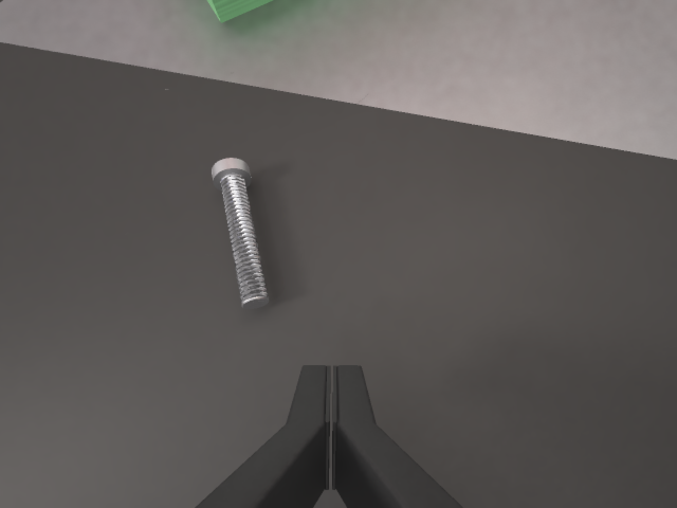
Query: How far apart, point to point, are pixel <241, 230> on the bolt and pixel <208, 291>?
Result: 3.3 centimeters
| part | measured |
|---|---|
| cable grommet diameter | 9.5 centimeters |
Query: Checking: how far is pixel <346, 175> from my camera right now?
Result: 18.2 centimeters
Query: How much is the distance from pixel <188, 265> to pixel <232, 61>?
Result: 14.2 centimeters
